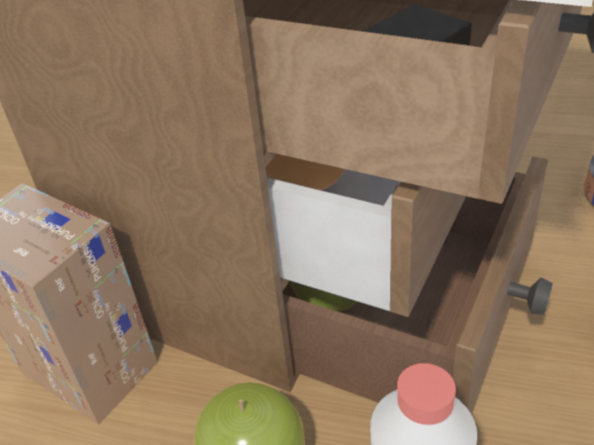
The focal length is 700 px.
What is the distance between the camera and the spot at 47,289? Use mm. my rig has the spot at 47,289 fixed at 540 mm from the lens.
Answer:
540 mm.
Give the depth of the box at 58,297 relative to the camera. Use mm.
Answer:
554 mm.
